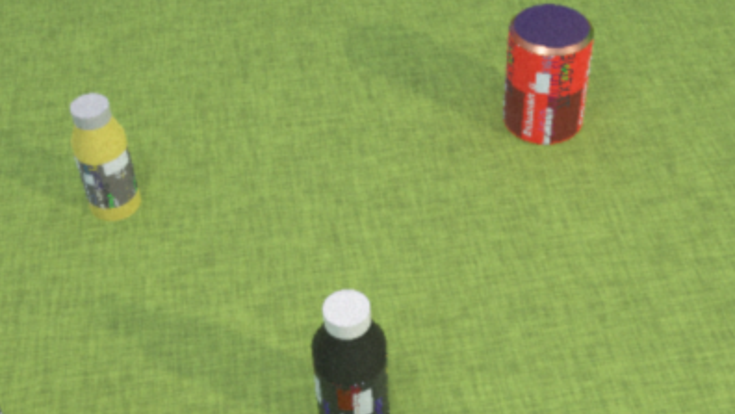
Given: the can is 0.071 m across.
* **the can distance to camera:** 0.942 m
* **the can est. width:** 0.071 m
